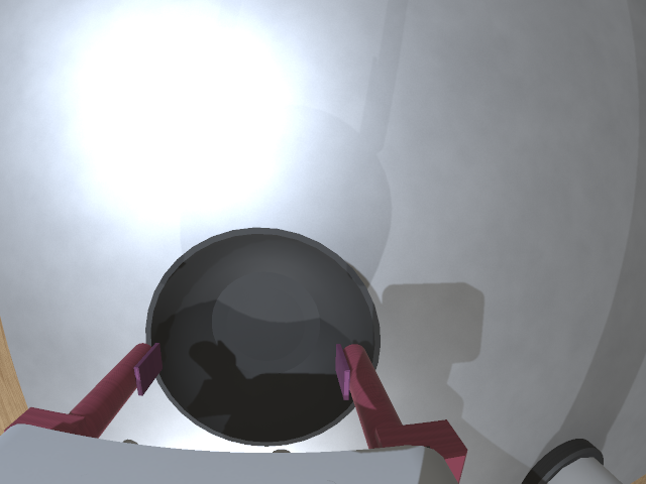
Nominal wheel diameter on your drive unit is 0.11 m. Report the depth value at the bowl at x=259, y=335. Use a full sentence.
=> In camera coordinates, the bowl at x=259, y=335 has a depth of 0.22 m.
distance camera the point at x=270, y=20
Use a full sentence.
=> The distance between the lens and the point at x=270, y=20 is 0.21 m.
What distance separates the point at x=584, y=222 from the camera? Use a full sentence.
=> The camera depth at the point at x=584, y=222 is 0.24 m.
